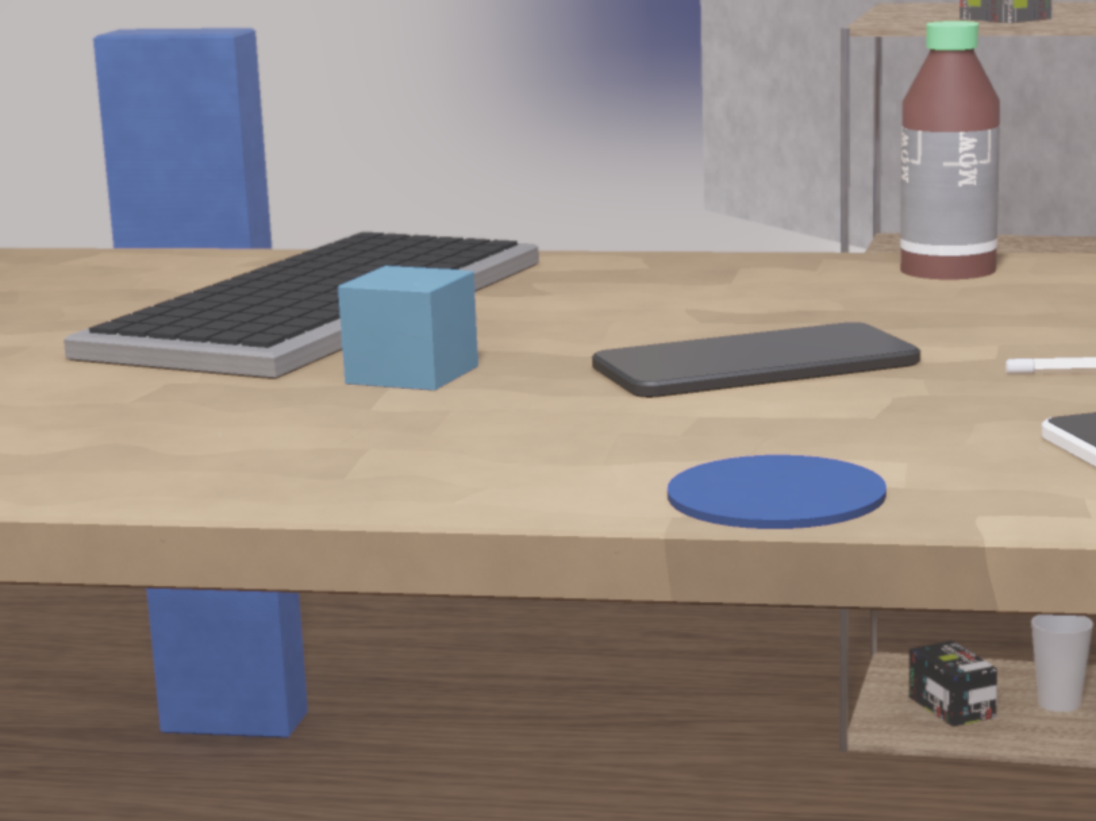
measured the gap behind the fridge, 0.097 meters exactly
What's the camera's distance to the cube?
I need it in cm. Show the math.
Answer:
Real span ~ 6.9 cm
Opposite edges: (341, 332), (476, 325)
Span in the image = sqrt((476 - 341)**2 + (332 - 325)**2) = 135 px
Focal length ~ 2180 px
Distance = focal length * real span / span in the image = 2180 * 6.9 / 135 = 111.4 cm
